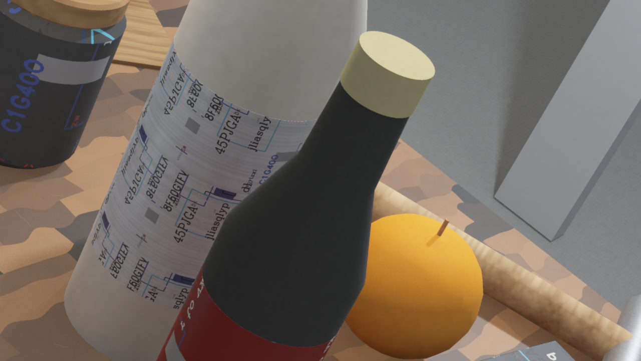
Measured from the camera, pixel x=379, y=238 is 77.7 cm away.
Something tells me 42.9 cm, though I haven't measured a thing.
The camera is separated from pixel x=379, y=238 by 77.7 cm.
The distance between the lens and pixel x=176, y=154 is 65.6 cm.
